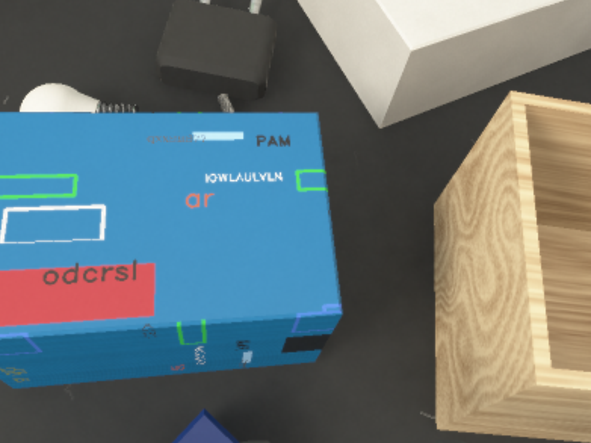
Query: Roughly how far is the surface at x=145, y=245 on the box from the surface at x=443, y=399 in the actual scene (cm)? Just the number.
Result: 10
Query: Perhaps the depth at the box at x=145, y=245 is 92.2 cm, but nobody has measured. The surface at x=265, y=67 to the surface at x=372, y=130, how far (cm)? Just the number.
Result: 4.7
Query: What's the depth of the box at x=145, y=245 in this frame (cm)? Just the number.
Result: 15.2
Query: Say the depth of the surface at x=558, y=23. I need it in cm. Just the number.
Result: 22.7
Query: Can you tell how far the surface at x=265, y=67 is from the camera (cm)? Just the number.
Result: 22.4
